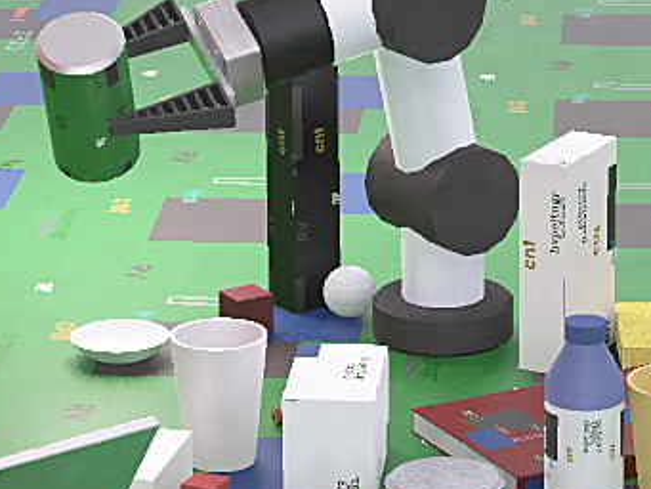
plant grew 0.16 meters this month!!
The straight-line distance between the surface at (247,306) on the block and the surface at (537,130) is 0.66 meters.
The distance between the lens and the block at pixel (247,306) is 2.97 meters.
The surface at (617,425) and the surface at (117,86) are 0.45 meters apart.
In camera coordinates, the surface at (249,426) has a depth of 2.69 meters.
